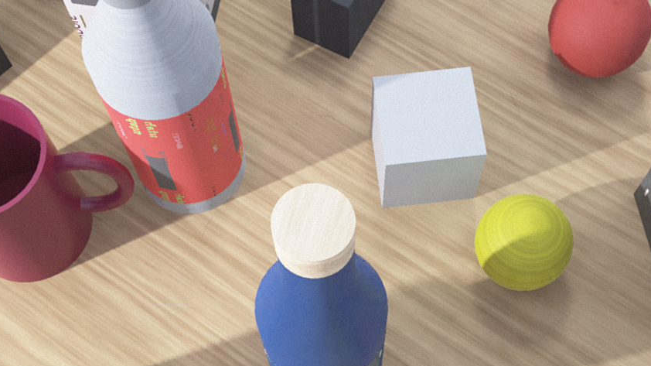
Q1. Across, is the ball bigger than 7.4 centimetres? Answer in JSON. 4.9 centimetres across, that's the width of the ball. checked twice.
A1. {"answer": false}

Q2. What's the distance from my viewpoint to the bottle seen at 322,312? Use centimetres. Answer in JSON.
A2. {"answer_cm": 33.1}

